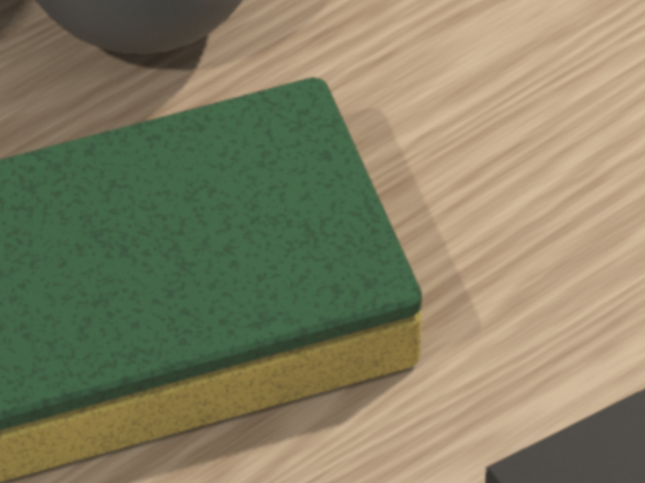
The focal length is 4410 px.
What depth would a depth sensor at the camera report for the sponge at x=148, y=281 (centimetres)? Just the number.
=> 92.4
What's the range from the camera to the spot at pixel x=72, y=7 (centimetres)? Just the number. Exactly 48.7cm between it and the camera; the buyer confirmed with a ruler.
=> 48.7
